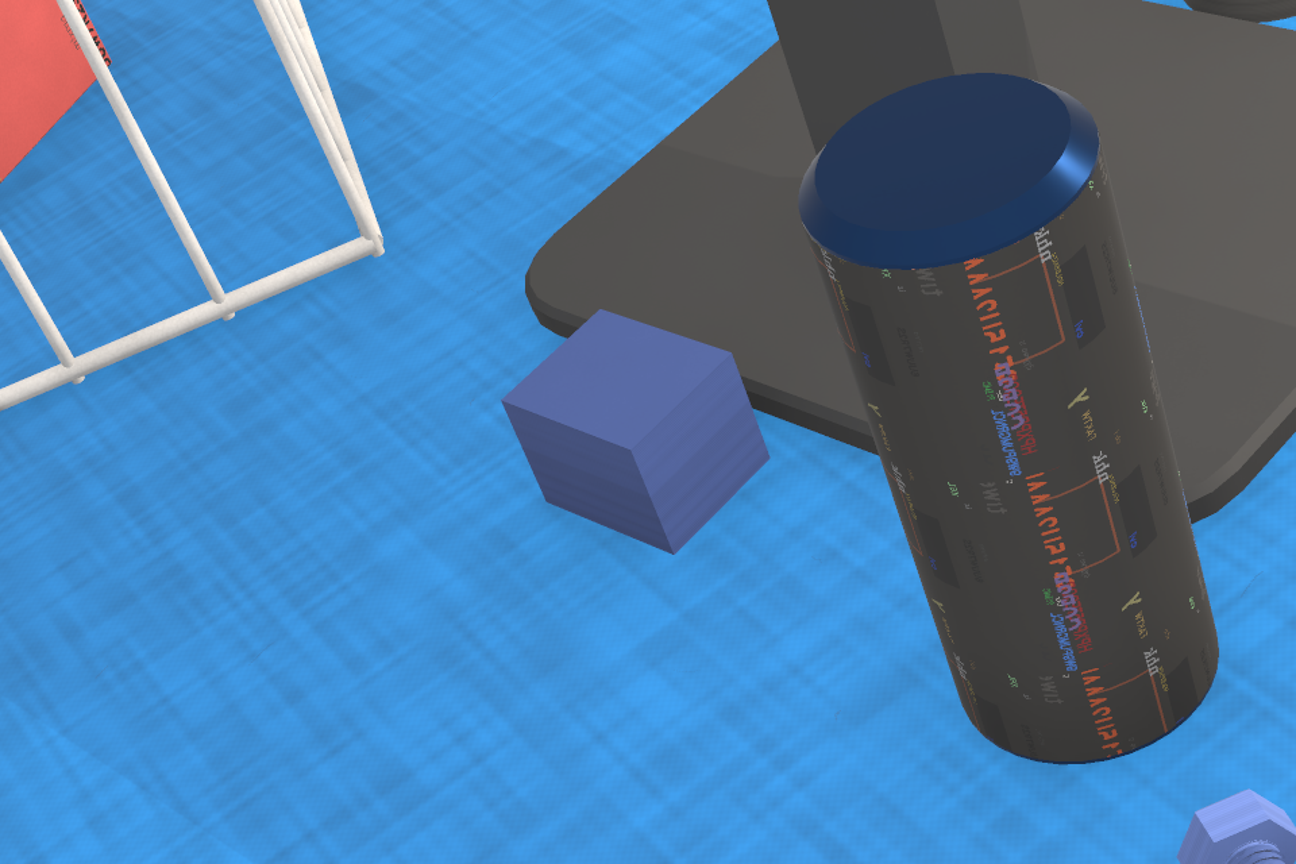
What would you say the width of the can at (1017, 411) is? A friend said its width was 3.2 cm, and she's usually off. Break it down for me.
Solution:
Depth ≈ 46.1 cm
Edges: (879, 453), (1159, 387)
Size in pixels = √((1159 - 879)² + (453 - 387)²) = 288 px
Focal length ≈ 2540 px
Actual size = depth × size in pixels / focal length = 46.1 × 288 / 2540 = 5.2 cm
